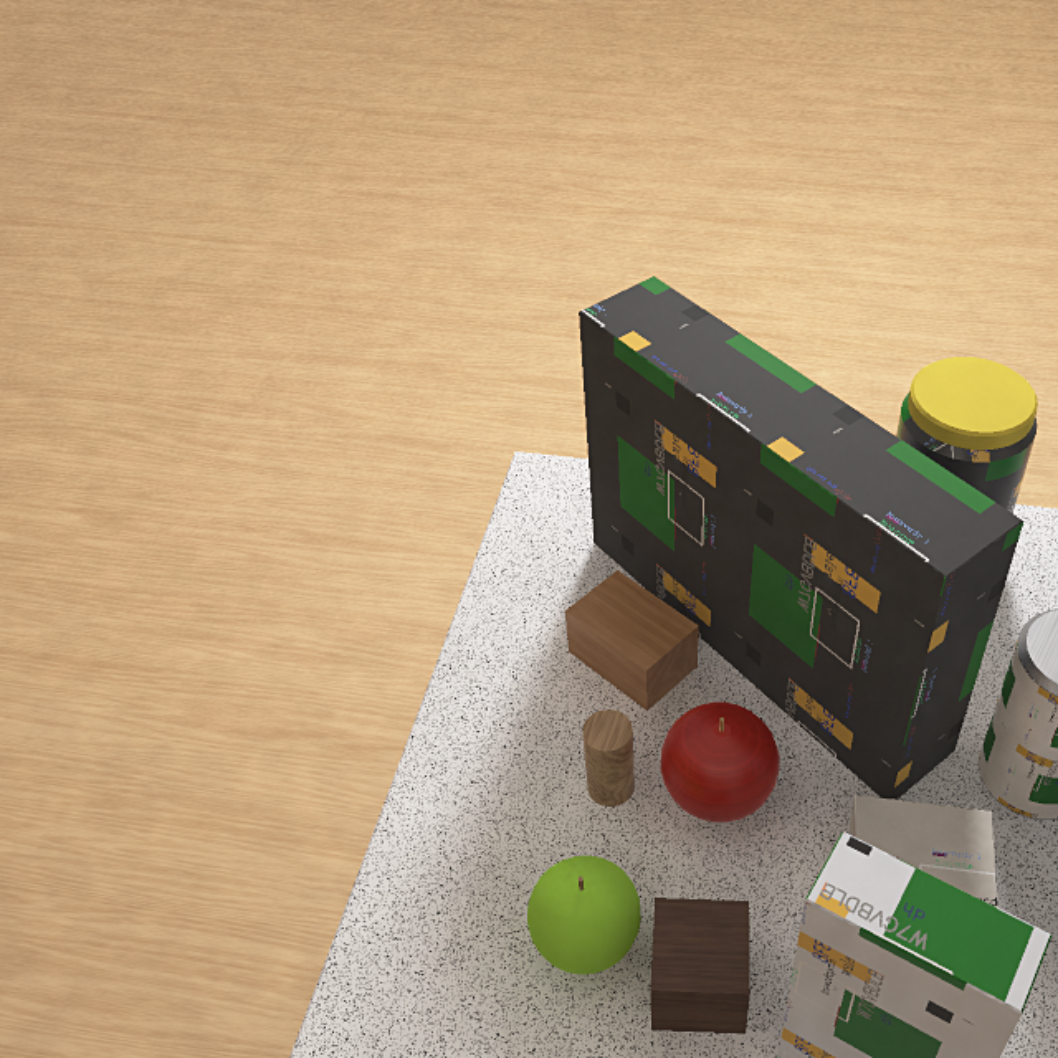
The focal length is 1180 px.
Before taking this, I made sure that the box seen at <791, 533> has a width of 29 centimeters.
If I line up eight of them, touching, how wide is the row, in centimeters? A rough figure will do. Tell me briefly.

It works out to 232 centimeters.

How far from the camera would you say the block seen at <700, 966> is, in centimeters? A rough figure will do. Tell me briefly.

Depth: 58 centimeters.

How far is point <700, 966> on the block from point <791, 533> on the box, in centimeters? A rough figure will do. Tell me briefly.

23 centimeters

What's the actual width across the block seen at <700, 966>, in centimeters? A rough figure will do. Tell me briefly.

5 centimeters wide.

